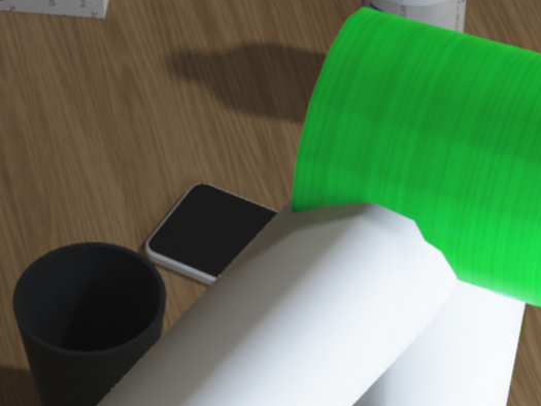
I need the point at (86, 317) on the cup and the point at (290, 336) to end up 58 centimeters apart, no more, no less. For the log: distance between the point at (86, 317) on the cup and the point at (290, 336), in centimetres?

45 cm

